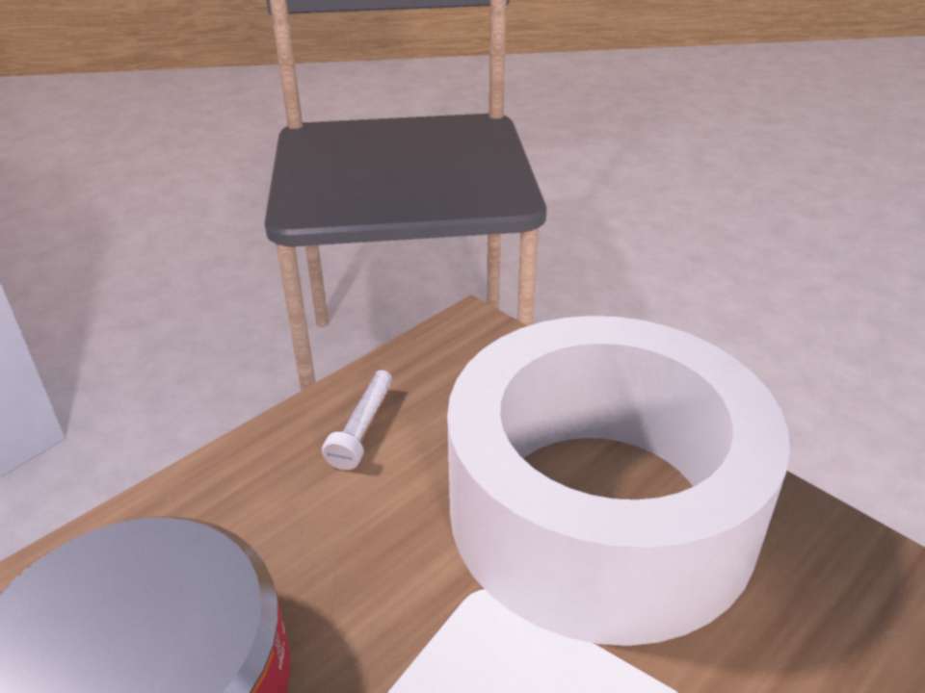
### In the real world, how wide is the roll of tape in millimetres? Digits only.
103

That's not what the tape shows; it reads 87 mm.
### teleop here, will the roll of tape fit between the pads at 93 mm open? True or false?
True.

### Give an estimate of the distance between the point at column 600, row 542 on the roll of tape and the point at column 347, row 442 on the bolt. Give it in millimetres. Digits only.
98

